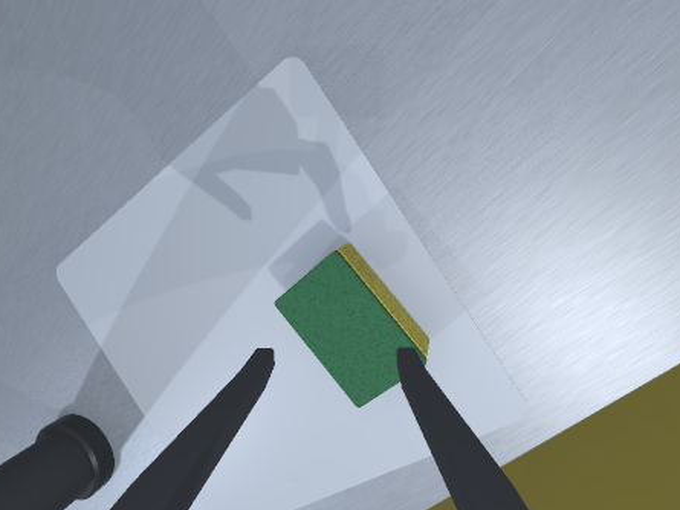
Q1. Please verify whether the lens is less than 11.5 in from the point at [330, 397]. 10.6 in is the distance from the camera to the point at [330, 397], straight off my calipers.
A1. yes

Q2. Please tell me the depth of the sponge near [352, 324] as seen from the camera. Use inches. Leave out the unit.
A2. 8.5

